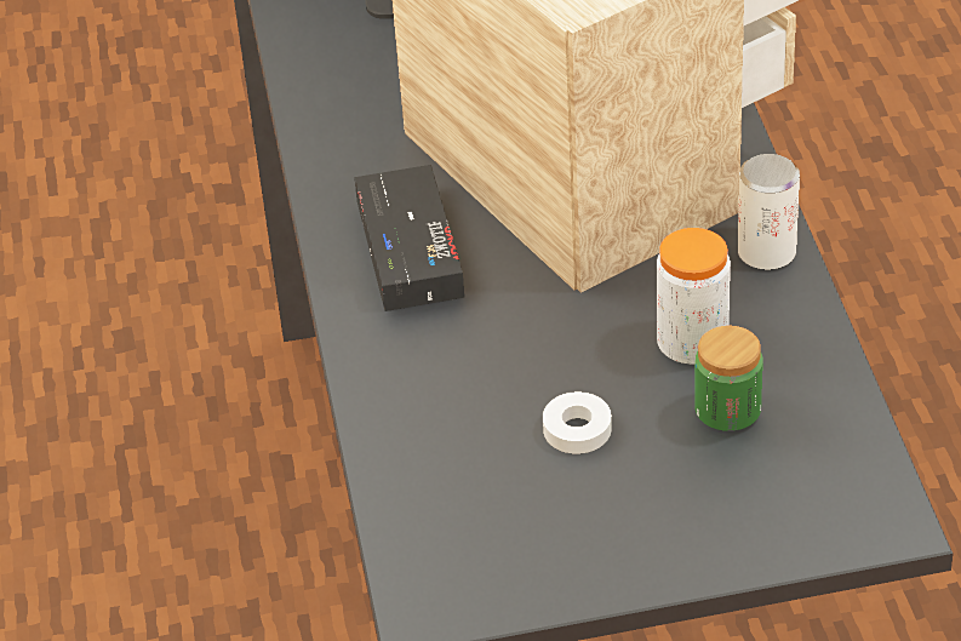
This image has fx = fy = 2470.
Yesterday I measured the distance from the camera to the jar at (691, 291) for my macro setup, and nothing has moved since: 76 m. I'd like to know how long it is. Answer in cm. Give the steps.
76 m can't be right, so I'll go by the picture.
Depth ≈ 264.0 cm
Endpoints: (693, 228), (693, 364)
Size in pixels = 364 - 228 = 136 px
Actual size = depth * size in pixels / focal length = 264.0 * 136 / 2470 = 14.5 cm
